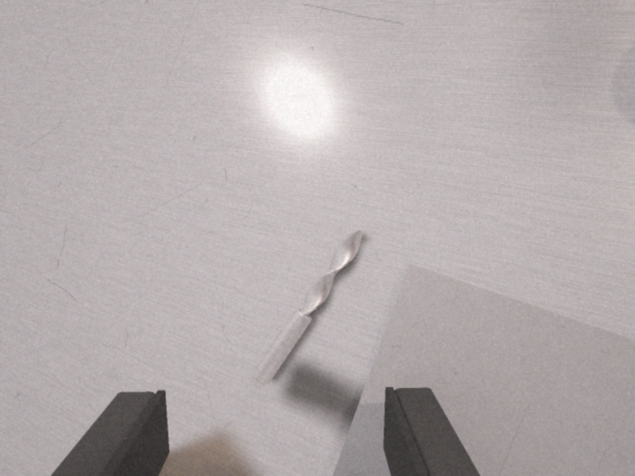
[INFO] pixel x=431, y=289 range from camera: 13.8 cm
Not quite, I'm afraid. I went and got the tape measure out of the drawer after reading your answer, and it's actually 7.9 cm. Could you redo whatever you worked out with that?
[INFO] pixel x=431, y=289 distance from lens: 7.9 cm
